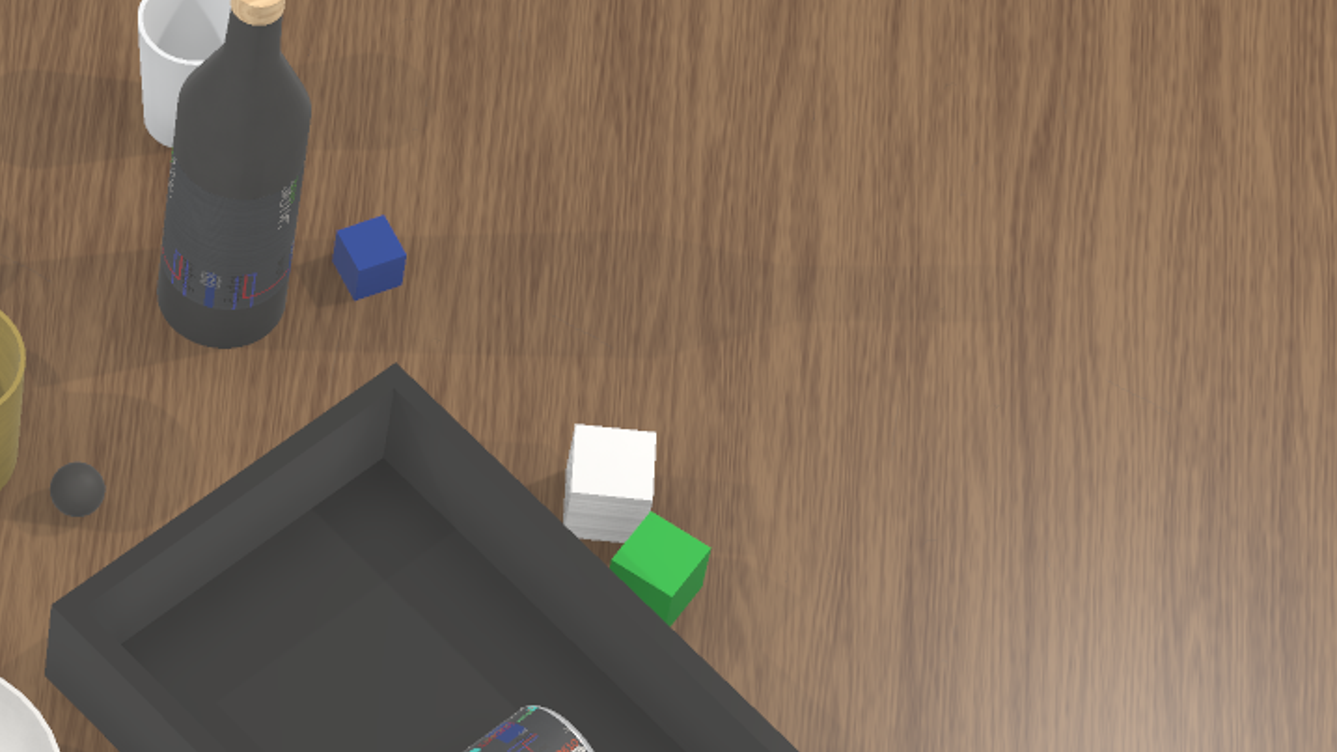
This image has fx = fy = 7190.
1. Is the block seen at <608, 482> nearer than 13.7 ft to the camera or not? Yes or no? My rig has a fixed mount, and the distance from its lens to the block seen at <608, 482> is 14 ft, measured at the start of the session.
No.
